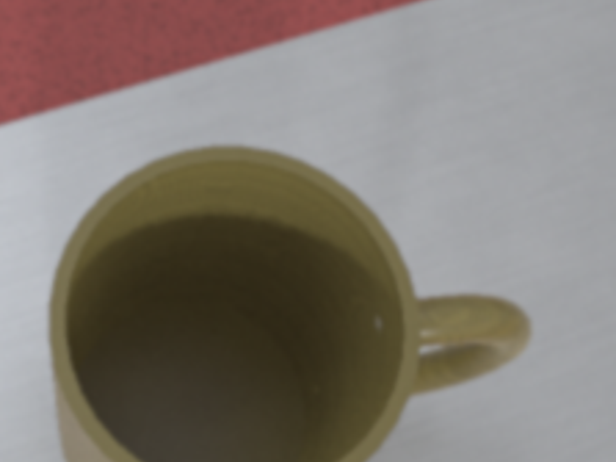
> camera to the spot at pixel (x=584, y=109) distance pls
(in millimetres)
364
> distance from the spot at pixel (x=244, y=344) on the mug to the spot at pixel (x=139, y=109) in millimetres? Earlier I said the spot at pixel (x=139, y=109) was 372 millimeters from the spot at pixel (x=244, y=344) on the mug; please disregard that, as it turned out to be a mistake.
76
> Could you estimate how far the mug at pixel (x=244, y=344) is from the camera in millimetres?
318
